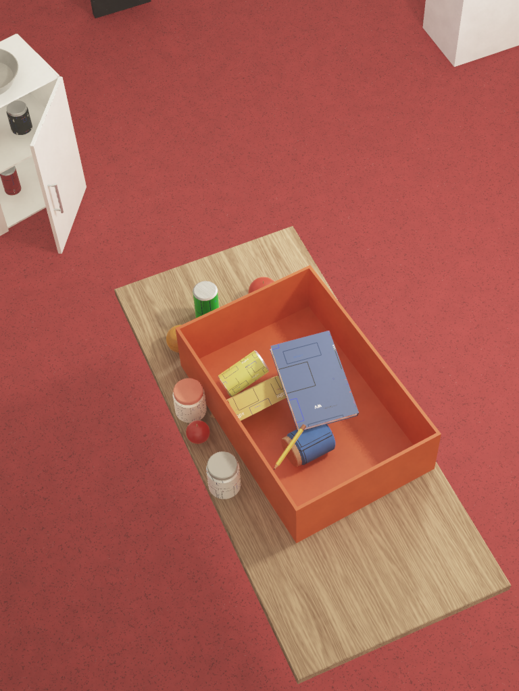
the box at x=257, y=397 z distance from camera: 2.9 m.
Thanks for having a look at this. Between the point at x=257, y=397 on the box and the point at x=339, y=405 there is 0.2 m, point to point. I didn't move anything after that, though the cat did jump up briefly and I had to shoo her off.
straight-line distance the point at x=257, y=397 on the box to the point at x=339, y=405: 0.2 m.
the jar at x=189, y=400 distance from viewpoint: 2.8 m.
